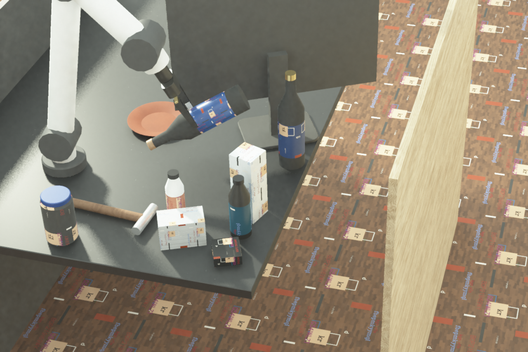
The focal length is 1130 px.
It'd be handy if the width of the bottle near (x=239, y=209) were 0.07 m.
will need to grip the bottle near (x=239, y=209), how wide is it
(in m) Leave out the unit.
0.06
